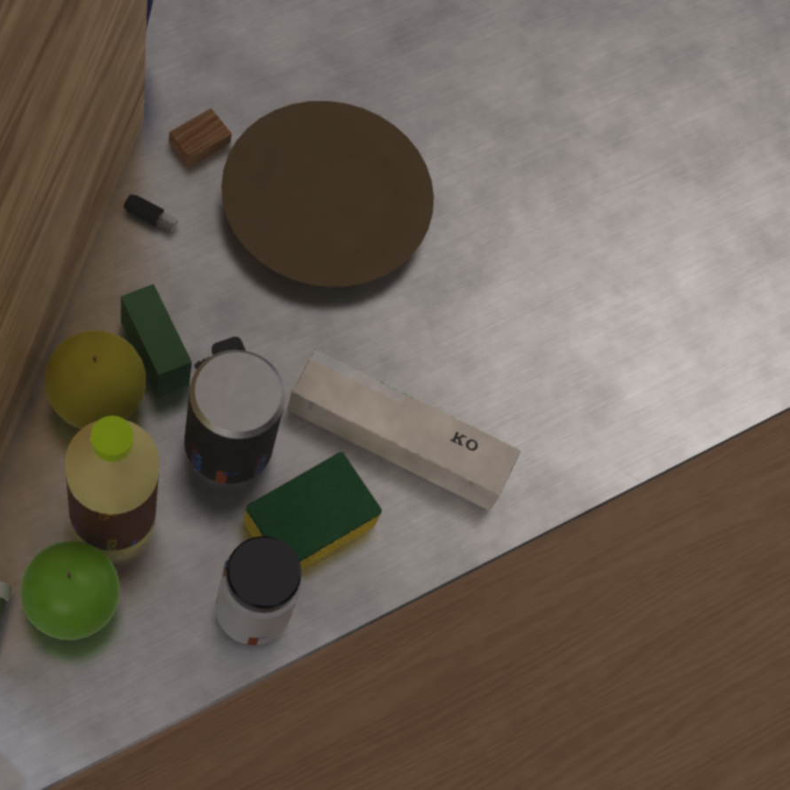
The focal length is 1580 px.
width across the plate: 186 millimeters
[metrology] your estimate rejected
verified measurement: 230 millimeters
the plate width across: 230 millimeters
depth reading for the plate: 1734 millimeters
